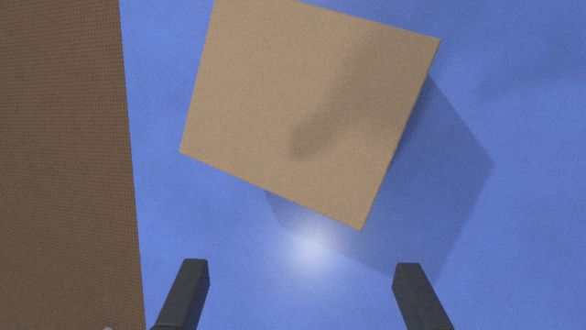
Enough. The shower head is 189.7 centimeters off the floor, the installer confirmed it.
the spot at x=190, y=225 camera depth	29.7 centimeters
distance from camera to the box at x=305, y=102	16 centimeters
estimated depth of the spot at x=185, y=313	9.1 centimeters
